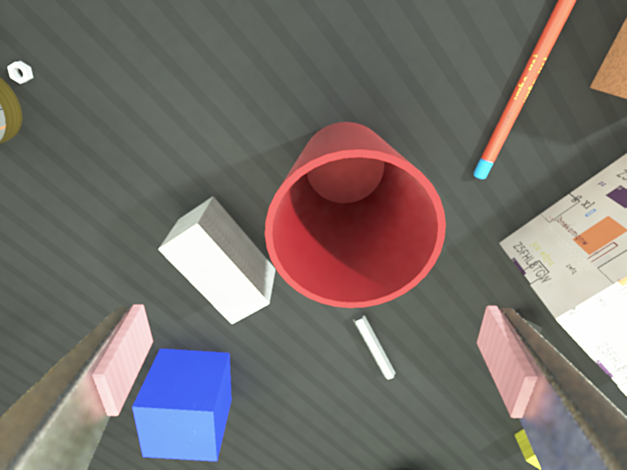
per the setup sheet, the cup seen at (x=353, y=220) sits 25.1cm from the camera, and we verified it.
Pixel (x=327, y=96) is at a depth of 24.1cm.
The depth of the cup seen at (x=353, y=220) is 25.1cm.
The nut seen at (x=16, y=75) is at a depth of 23.6cm.
